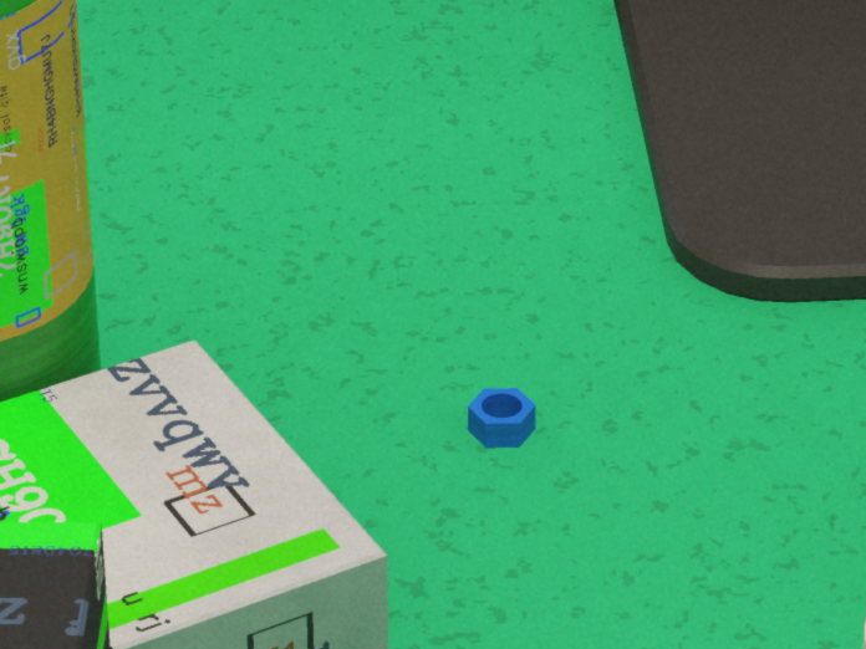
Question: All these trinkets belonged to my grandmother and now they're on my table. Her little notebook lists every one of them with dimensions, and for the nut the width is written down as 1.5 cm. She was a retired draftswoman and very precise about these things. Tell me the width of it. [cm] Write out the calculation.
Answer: Physical size ~ 1.5 cm (your figure)
So the width is 1.5 cm.
